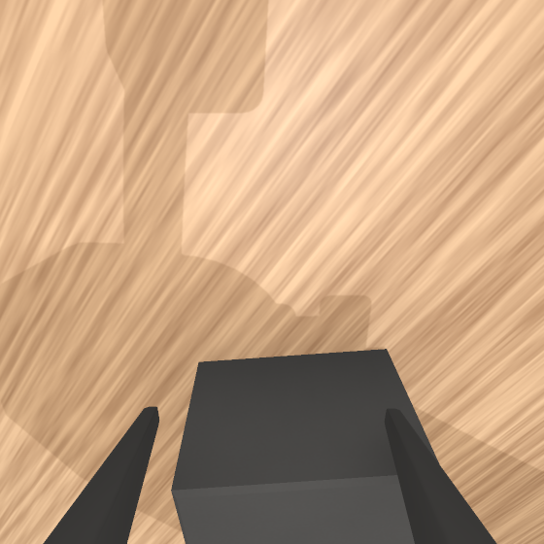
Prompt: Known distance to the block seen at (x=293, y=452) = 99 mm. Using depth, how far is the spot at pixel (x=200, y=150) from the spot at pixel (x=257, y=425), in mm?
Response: roughly 74 mm

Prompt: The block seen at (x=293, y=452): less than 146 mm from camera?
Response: yes

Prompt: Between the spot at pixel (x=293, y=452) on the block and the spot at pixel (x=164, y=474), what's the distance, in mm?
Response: roughly 84 mm

